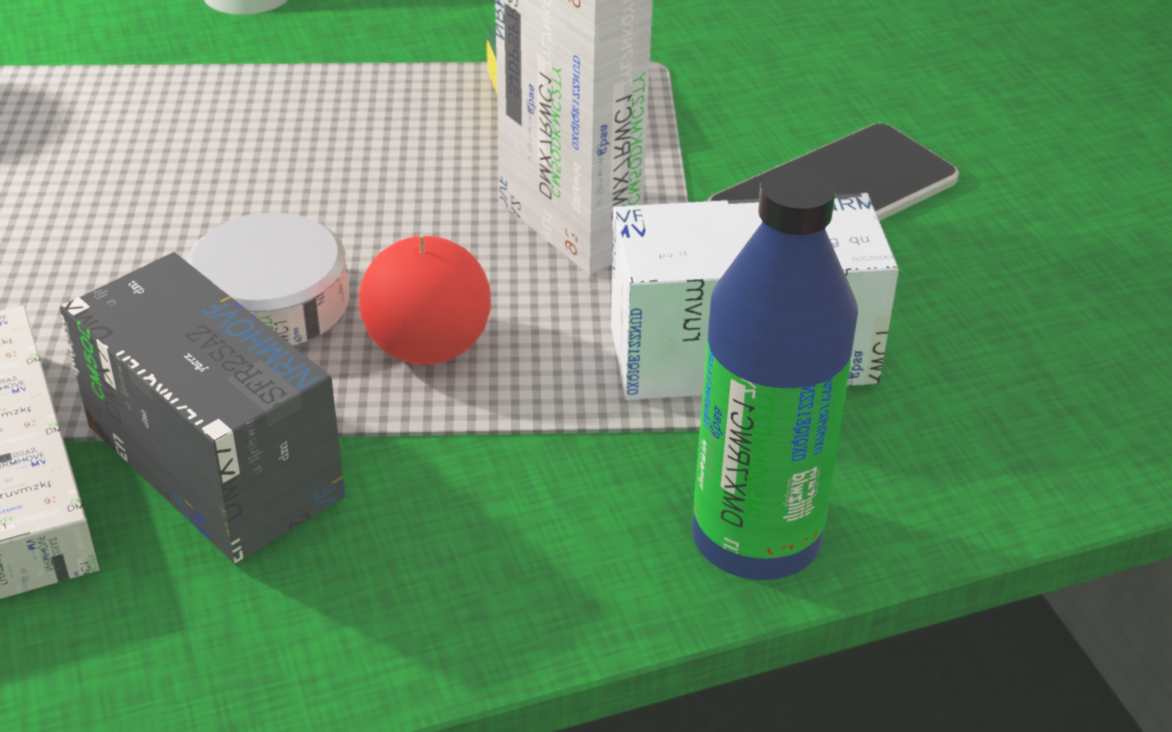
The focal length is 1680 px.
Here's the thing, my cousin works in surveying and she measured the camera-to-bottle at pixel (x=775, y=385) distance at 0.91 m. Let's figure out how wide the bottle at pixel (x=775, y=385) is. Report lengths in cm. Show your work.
Depth = 91.0 cm (as stated)
Opposite edges: (705, 366), (847, 379)
Size in pixels = sqrt((847 - 705)**2 + (379 - 366)**2) = 143 px
Actual size = depth * size in pixels / focal length = 91.0 * 143 / 1680 = 7.7 cm
